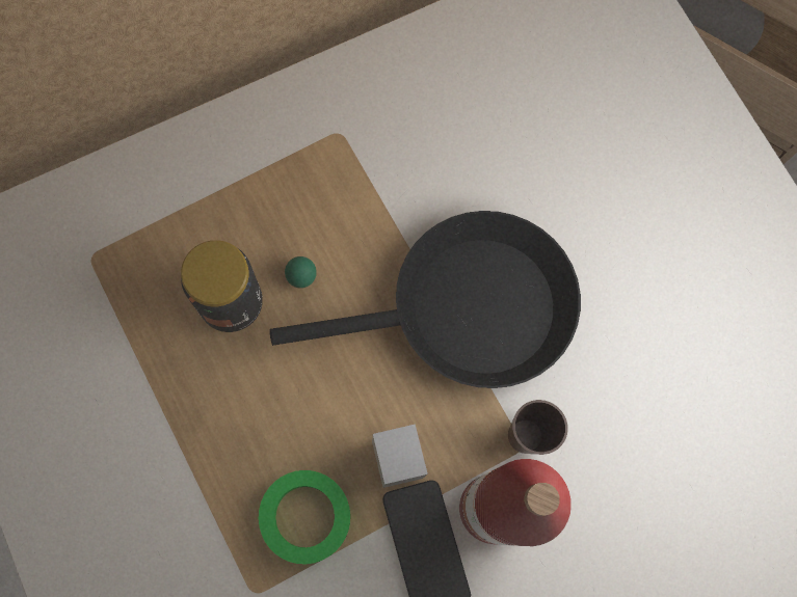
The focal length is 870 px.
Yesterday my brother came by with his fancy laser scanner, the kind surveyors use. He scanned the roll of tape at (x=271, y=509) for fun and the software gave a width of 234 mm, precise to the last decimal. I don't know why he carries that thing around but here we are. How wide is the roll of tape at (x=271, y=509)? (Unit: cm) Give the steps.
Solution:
Real size ≈ 23.4 cm (your figure)
There's nothing to calculate: the width is 23.4 cm.
